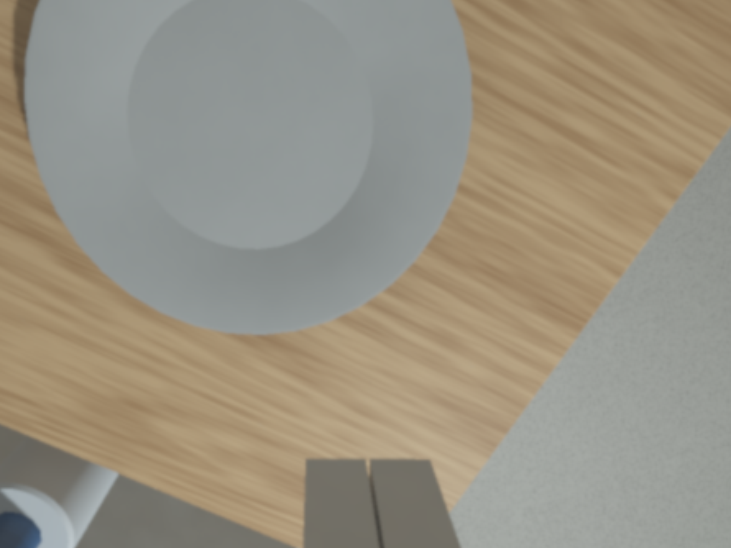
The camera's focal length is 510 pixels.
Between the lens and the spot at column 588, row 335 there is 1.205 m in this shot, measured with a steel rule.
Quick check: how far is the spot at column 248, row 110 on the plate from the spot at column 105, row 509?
0.491 m
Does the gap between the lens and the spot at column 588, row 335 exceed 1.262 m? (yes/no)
no
